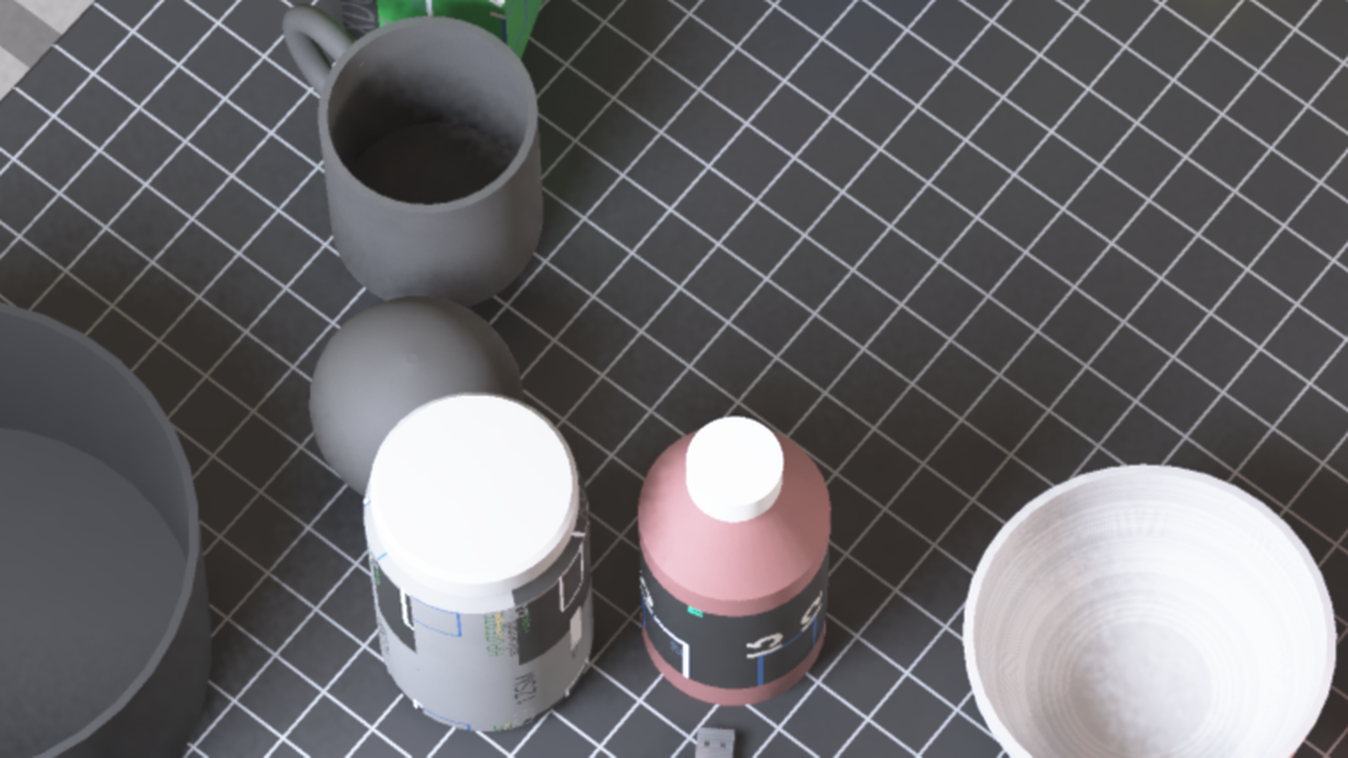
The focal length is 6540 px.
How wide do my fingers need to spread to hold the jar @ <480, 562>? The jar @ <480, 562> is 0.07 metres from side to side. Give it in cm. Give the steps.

True span = 7.0 cm (given)
No estimate is needed, so the answer is 7.0 cm.
